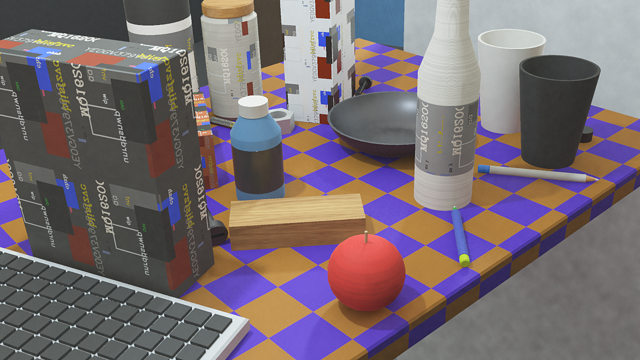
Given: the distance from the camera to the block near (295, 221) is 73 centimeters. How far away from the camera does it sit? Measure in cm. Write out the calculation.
Distance from the camera = 73.0 cm (given)
Answer: 73.0 cm
